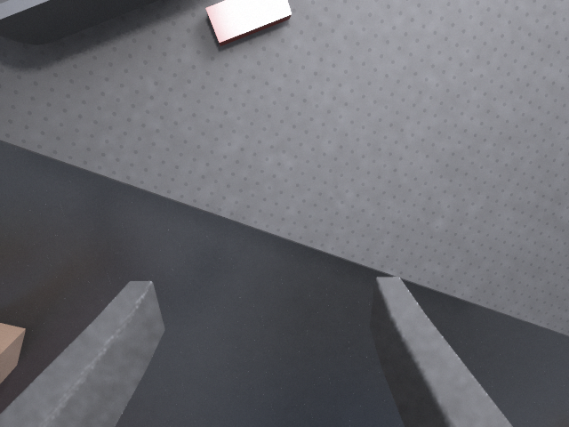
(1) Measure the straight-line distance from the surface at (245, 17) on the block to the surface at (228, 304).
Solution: 48 in
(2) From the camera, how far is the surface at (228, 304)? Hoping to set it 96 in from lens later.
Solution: 53 in
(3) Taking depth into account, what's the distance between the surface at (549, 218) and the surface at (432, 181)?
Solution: 6 in
